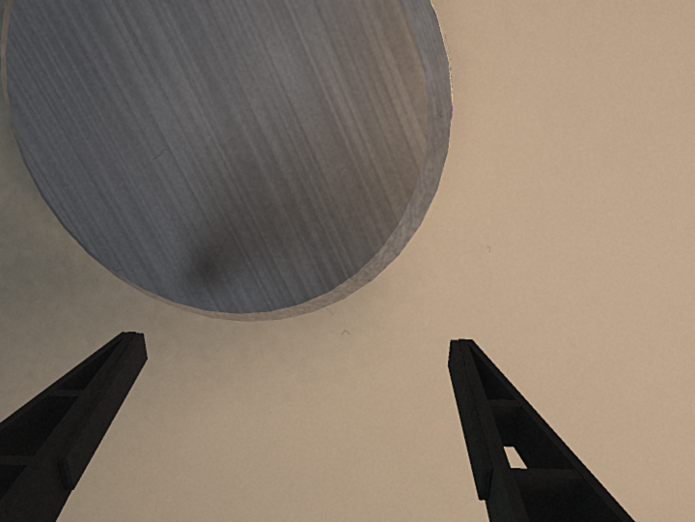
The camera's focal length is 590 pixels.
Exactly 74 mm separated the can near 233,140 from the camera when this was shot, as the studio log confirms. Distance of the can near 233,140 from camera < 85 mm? Yes.
